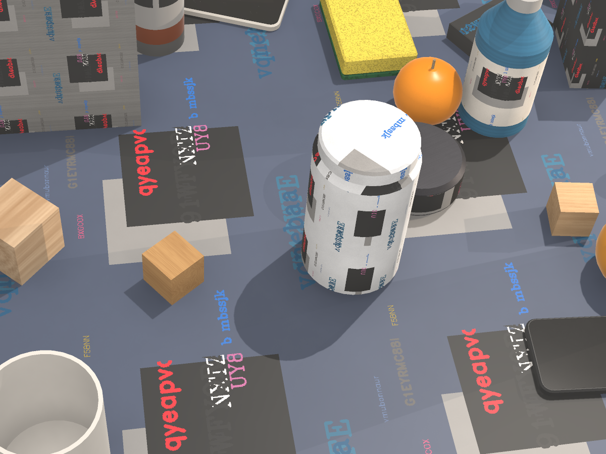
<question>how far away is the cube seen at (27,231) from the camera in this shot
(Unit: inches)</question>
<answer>35.7 inches</answer>
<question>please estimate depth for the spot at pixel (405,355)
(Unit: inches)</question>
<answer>36.2 inches</answer>
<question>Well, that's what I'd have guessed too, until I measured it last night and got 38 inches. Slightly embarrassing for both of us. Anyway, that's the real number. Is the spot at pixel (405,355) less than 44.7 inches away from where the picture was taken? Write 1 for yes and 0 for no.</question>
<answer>1</answer>
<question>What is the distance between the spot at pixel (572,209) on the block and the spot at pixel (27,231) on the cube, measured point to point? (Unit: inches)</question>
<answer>18.4 inches</answer>
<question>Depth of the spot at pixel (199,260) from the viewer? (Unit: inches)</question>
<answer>38.1 inches</answer>
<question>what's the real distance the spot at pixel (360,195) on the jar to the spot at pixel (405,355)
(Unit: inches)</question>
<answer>6.1 inches</answer>
